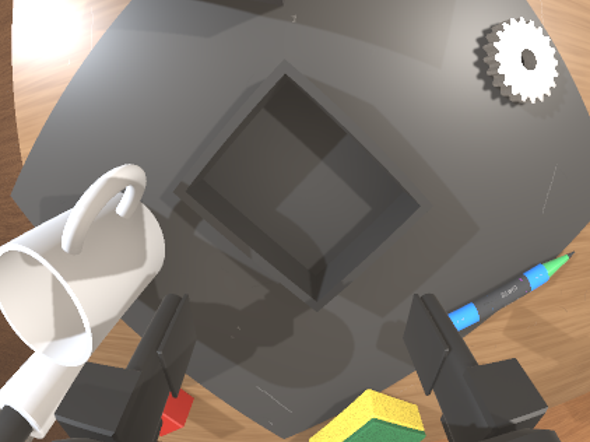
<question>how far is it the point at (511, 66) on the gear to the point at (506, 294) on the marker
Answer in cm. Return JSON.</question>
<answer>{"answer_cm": 14.3}</answer>
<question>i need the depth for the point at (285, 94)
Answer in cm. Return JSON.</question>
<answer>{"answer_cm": 15.7}</answer>
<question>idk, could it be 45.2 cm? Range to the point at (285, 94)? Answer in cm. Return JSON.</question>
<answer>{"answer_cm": 15.7}</answer>
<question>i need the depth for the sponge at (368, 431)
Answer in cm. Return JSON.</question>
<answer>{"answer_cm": 19.4}</answer>
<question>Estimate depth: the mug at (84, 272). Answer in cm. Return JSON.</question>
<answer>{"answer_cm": 11.4}</answer>
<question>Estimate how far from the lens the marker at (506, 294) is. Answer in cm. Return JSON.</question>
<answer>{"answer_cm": 18.2}</answer>
